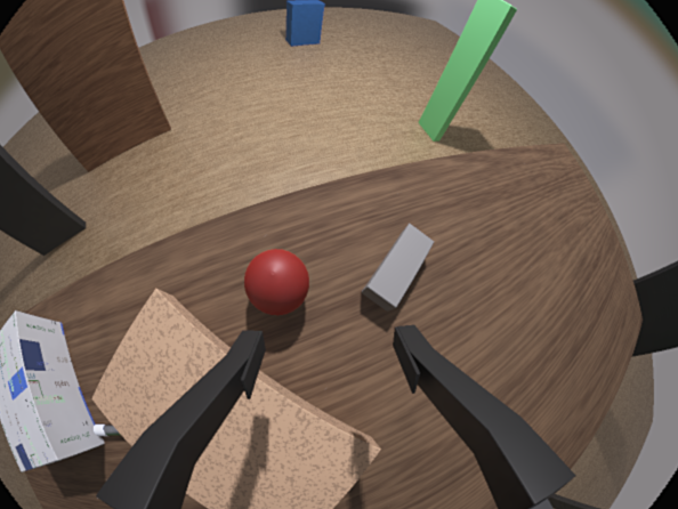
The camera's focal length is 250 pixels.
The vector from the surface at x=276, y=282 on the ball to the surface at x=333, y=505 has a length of 204 millimeters.
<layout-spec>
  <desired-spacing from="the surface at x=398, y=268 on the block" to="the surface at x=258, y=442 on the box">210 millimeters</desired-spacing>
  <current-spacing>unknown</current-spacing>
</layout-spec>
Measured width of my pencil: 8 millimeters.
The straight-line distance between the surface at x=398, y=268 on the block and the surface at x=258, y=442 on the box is 198 millimeters.
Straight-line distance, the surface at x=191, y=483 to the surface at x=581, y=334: 568 millimeters.
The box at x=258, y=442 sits 153 millimeters from the camera.
